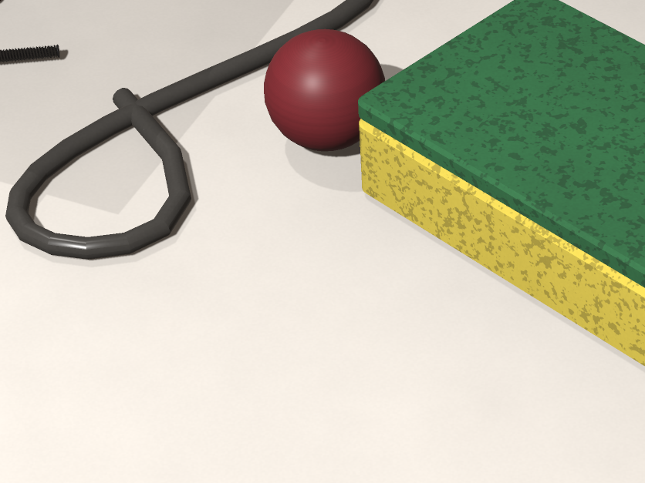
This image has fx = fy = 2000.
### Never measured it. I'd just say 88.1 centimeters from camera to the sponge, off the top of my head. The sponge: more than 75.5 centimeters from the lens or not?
no

